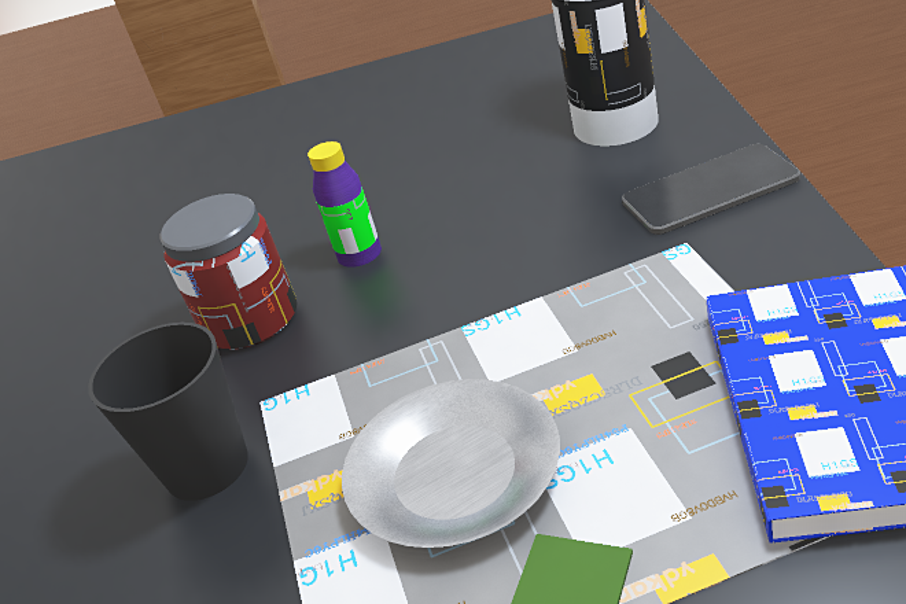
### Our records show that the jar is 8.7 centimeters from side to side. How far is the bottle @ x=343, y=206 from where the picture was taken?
88.9 centimeters

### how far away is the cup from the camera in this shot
67.3 centimeters

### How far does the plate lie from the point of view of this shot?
69.3 centimeters

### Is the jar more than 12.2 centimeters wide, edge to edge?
nope

